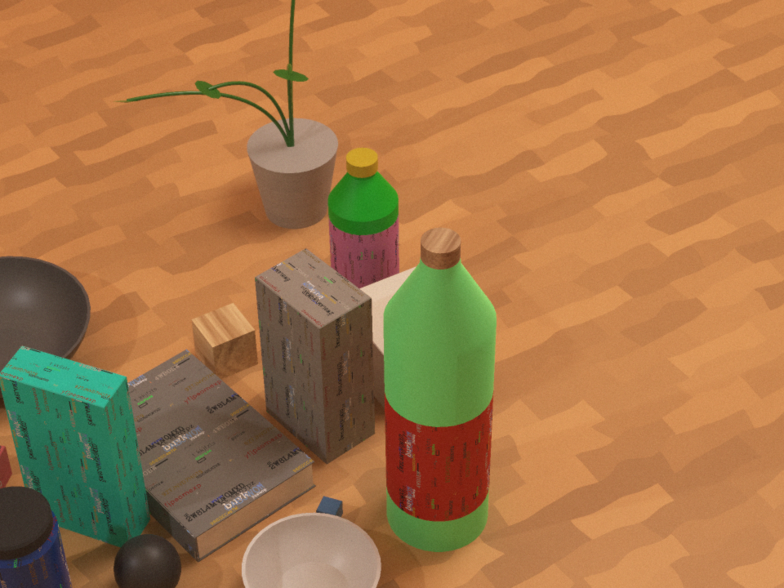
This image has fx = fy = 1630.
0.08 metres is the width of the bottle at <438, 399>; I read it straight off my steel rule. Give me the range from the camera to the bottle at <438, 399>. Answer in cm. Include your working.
Actual size ≈ 8.0 cm, as given
Edges: (385, 389), (492, 389)
Size in pixels = 492 − 385 = 107 px
Depth = focal length × actual size / size in pixels = 1630 × 8.0 / 107 = 121.9 cm
